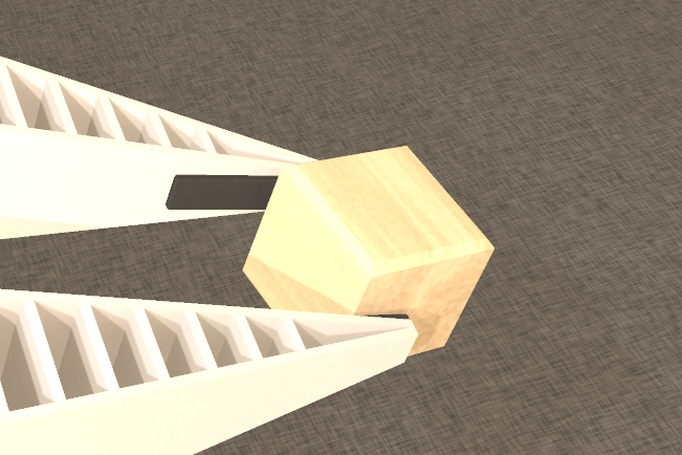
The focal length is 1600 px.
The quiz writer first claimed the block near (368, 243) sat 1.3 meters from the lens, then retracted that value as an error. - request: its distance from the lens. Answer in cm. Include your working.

Physical size ≈ 3.4 cm
Opposite edges: (269, 200), (477, 280)
Apparent size = √((477 - 269)² + (280 - 200)²) = 223 px
Distance from the camera = focal length × physical size / apparent size = 1600 × 3.4 / 223 = 24.4 cm
